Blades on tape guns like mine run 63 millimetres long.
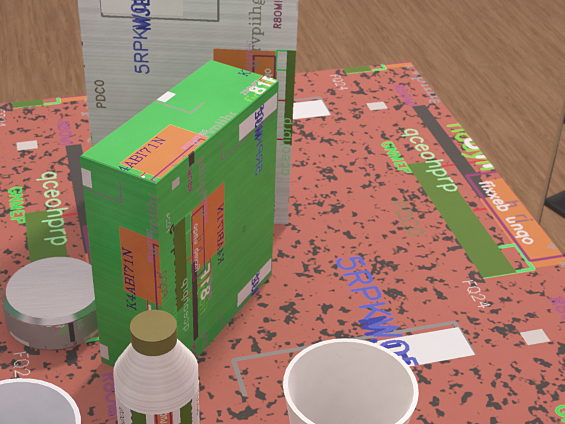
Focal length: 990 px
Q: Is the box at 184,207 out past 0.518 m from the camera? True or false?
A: true
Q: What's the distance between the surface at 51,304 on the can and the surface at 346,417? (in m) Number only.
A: 0.254
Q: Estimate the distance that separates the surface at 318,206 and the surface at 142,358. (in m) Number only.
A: 0.372
